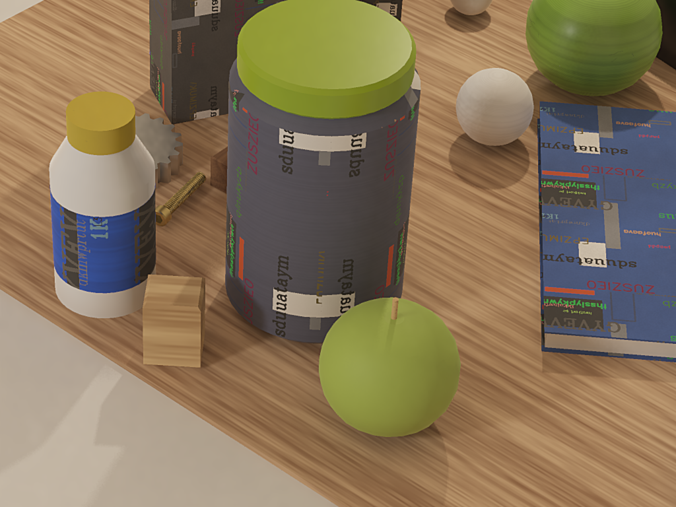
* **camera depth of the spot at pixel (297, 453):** 86 centimeters.
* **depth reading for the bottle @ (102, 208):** 88 centimeters.
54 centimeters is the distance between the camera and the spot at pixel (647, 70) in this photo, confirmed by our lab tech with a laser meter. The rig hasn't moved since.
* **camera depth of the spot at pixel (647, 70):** 54 centimeters.
